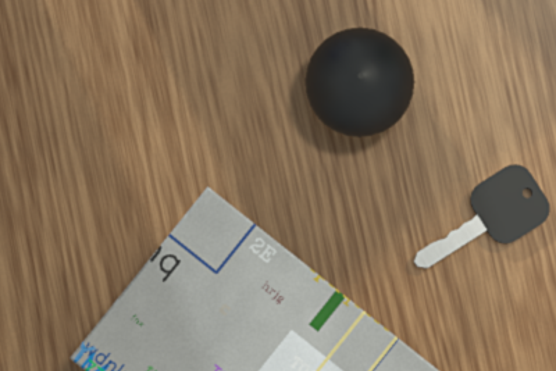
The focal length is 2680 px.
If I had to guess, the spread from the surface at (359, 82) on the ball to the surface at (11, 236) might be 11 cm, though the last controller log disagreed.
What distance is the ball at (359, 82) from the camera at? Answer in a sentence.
It's about 102.4 cm away.
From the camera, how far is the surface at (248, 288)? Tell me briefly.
Around 99.1 cm.
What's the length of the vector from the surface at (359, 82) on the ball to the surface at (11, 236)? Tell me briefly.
About 15.4 cm, straight-line.
